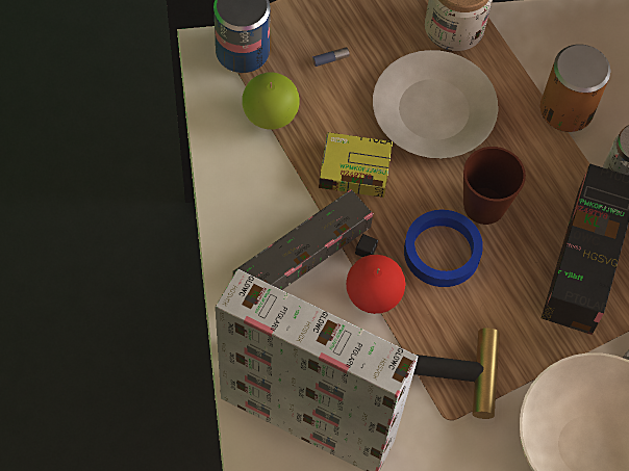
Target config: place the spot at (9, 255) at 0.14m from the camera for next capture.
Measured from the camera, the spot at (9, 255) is 2.86m away.
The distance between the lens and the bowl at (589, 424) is 1.78m.
